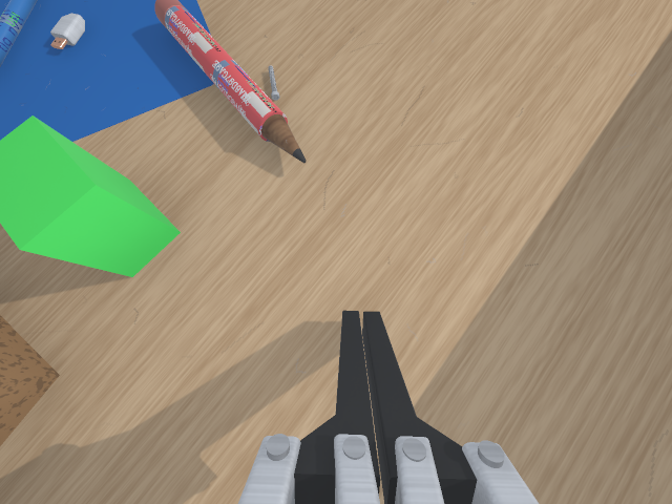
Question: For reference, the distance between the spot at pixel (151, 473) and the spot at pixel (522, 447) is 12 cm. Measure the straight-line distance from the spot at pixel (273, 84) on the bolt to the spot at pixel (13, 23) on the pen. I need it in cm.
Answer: 15.8

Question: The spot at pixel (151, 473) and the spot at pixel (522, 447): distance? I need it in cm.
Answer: 12

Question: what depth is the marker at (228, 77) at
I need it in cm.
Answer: 12

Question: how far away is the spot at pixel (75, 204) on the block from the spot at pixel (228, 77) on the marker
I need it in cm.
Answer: 7.9

